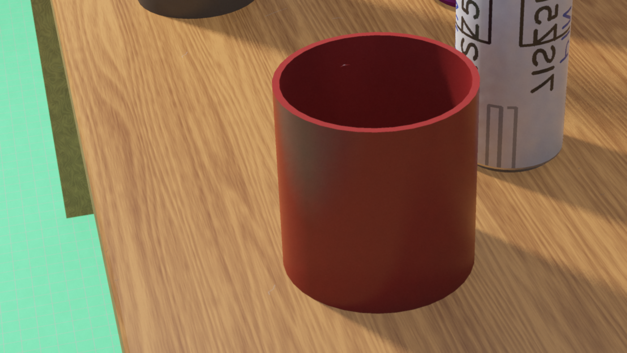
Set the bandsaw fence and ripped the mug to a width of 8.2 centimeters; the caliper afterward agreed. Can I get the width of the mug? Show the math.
True size ≈ 8.2 cm (your figure)
So the width is 8.2 cm.
